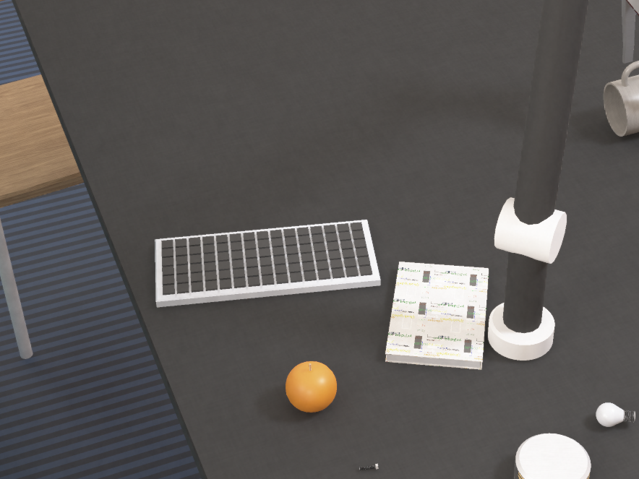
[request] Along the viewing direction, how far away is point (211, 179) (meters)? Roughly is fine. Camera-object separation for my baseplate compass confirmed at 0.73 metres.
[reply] 1.9 metres
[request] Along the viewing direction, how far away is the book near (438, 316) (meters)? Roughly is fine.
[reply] 1.7 metres
